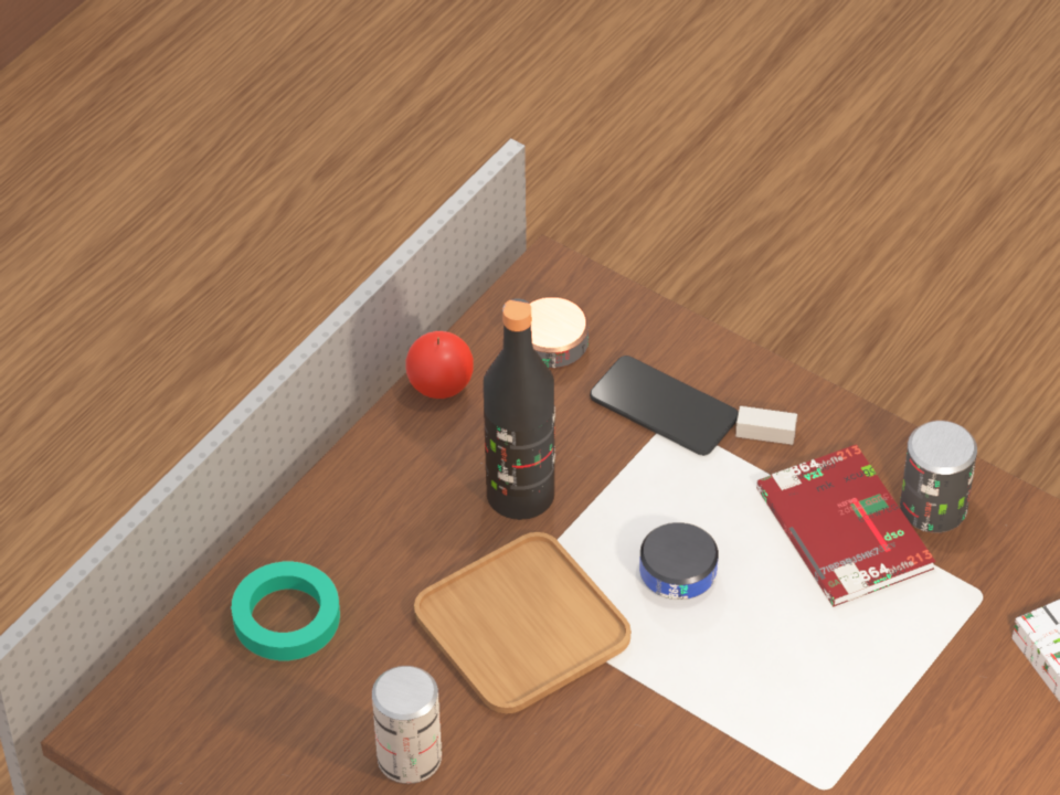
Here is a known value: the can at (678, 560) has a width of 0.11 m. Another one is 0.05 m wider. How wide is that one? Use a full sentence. That comes to 0.16 m.
